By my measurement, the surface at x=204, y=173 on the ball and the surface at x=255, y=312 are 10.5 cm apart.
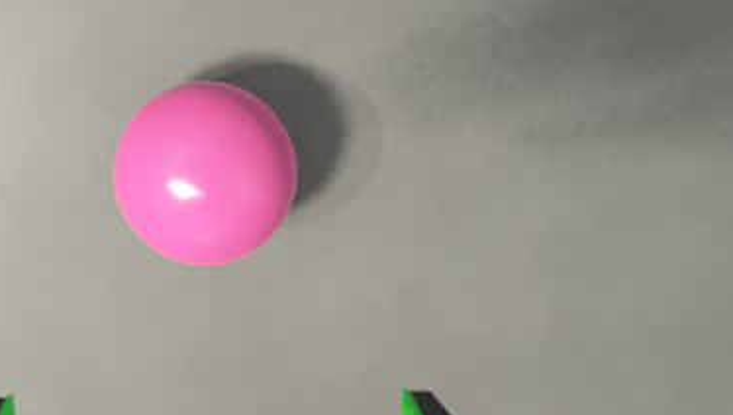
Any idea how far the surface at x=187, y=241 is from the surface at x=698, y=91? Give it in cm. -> around 22.5 cm
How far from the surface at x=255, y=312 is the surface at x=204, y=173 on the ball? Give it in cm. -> 10.5 cm
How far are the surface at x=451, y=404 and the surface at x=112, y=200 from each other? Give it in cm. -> around 17.7 cm
